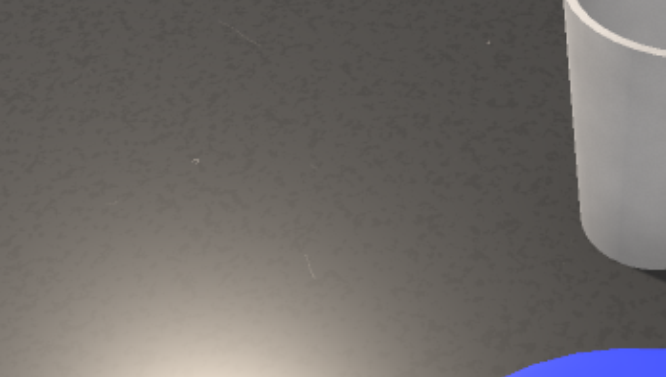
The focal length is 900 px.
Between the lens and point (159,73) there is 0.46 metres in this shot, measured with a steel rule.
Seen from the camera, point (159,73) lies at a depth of 0.46 metres.
